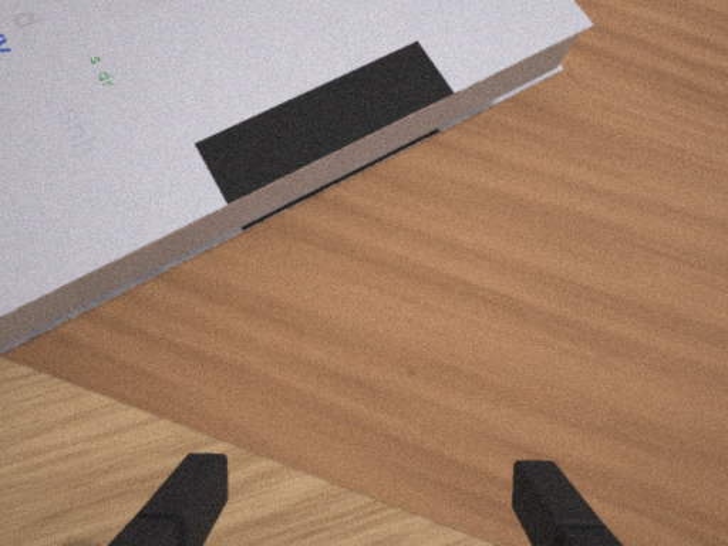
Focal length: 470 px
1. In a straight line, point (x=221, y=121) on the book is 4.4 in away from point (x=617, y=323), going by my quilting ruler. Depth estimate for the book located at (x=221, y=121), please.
4.3 in
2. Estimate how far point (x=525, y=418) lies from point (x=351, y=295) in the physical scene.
2.1 in
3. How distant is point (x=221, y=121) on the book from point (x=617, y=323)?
4.4 in
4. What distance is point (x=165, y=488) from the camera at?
3 in
